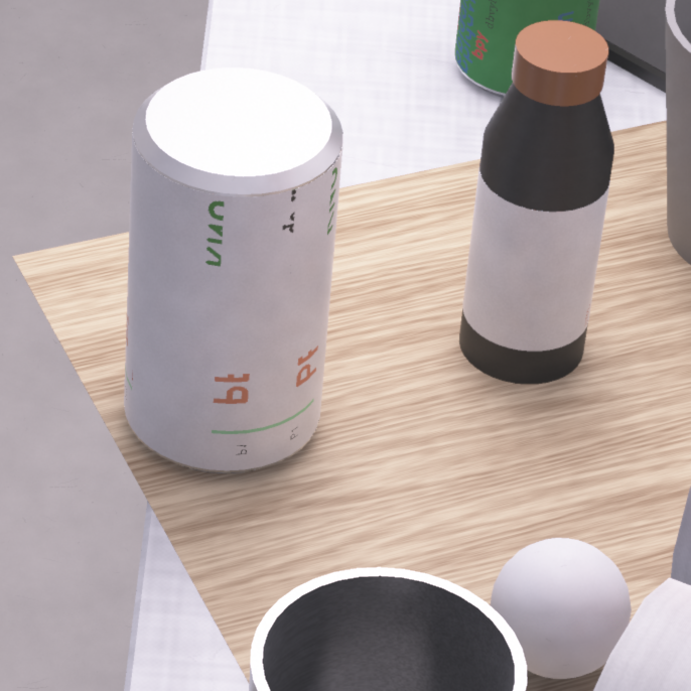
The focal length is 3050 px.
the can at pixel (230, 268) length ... 5.2 in
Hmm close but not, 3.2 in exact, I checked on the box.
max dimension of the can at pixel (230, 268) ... 3.2 in
